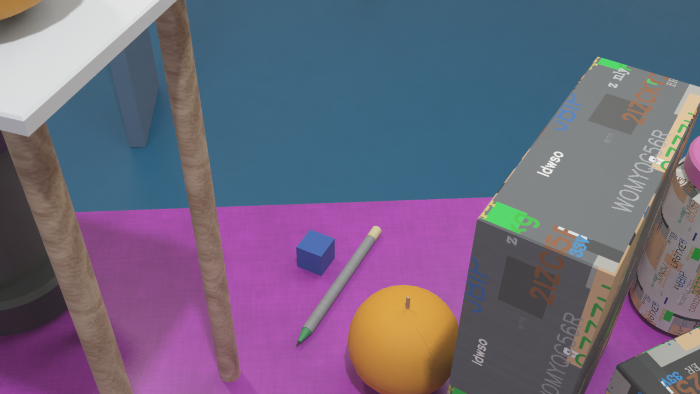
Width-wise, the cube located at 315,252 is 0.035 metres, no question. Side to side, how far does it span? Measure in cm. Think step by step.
True size ~ 3.5 cm (given)
There's nothing to calculate: the width is 3.5 cm.
